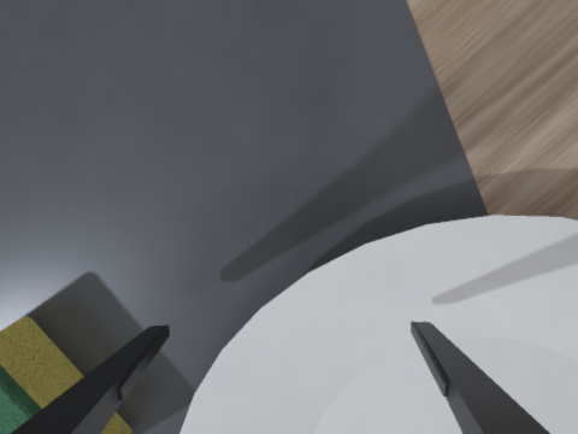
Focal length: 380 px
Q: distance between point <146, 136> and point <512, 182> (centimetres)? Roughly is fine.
15 cm
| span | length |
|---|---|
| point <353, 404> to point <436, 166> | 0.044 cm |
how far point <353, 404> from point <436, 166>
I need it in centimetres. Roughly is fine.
About 11 cm, going by the photo. Is 0.044 cm a typo?
